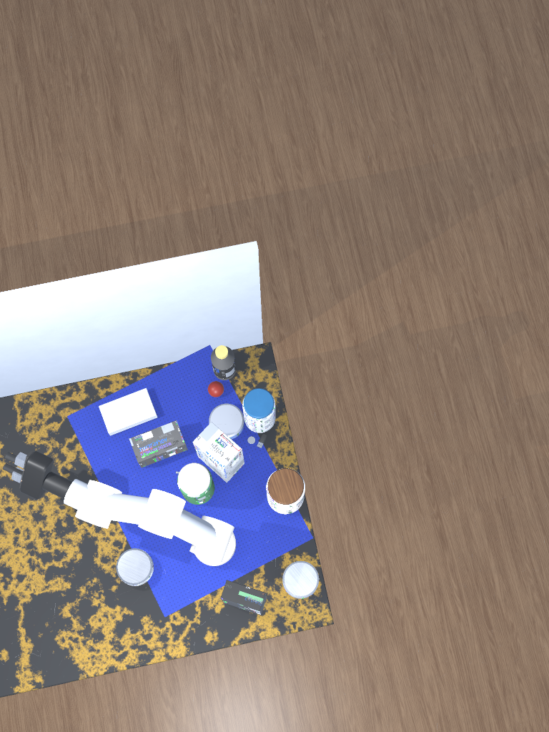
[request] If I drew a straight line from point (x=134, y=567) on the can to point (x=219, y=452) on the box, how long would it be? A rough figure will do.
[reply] 0.3 meters
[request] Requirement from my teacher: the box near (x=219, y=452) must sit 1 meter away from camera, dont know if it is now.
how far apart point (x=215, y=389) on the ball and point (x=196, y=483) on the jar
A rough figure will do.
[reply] 0.3 meters
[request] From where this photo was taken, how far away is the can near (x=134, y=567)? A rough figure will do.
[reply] 2.5 meters
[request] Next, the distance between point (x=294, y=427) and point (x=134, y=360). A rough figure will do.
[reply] 0.5 meters
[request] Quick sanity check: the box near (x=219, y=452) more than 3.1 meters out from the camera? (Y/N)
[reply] N
